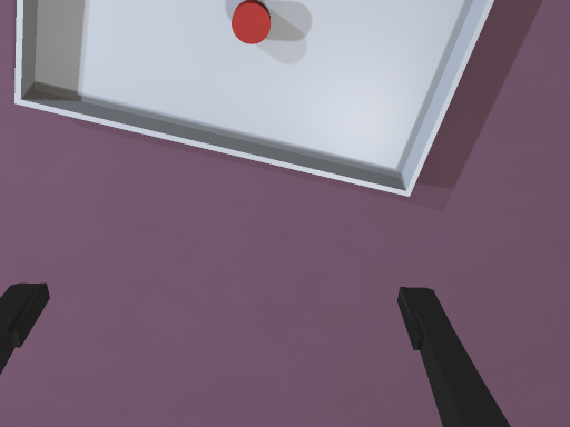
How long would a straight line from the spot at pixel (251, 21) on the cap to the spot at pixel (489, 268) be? about 31.6cm
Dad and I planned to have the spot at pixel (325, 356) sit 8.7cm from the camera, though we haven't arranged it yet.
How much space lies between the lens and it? about 54.5cm
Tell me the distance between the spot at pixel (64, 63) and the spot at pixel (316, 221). about 23.9cm
